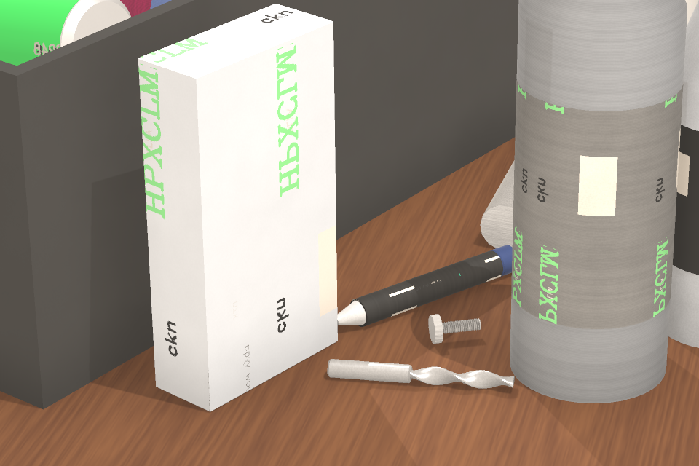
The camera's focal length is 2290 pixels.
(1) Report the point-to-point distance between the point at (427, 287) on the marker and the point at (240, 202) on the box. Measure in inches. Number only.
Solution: 6
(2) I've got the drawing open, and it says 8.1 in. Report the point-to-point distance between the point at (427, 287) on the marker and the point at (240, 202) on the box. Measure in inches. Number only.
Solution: 8.1
